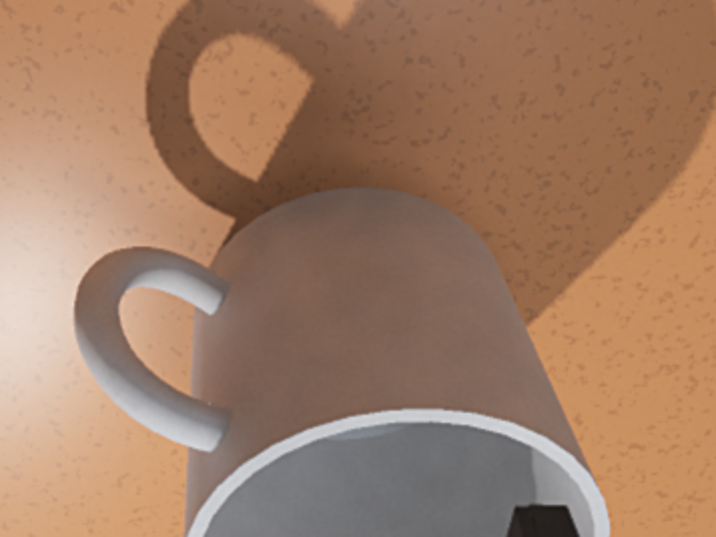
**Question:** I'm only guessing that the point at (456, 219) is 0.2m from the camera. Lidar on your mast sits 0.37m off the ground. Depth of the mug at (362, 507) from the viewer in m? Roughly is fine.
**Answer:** 0.27m

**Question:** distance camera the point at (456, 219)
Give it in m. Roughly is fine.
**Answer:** 0.25m

